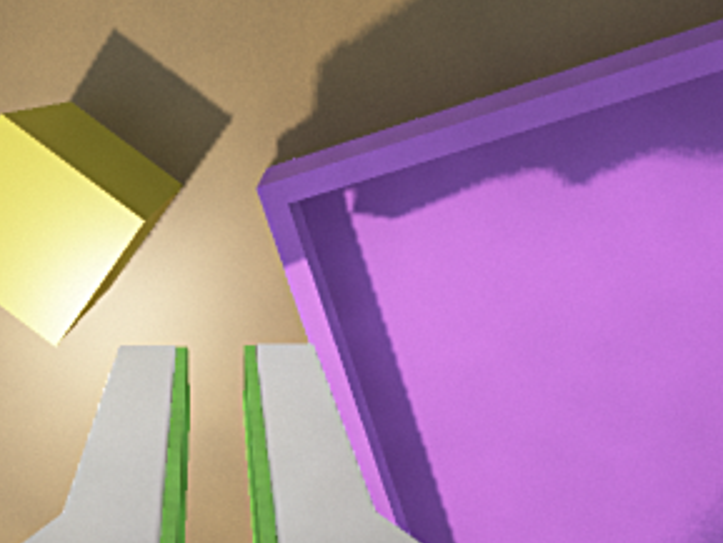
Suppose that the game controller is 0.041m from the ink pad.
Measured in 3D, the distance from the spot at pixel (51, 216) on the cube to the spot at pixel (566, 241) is 0.107m.
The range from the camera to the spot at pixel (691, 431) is 0.164m.
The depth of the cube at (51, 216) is 0.108m.
